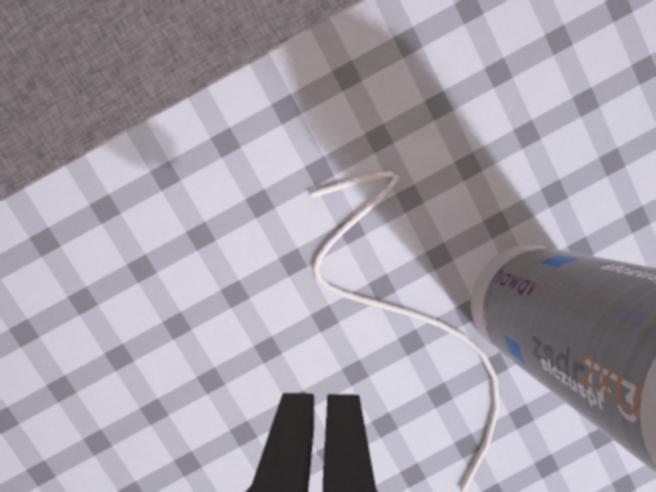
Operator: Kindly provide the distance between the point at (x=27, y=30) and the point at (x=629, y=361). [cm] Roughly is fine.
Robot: 112
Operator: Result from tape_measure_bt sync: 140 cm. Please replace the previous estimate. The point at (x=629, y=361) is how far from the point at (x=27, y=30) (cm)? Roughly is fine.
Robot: 140
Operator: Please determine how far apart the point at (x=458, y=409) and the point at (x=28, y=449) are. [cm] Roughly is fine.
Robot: 29
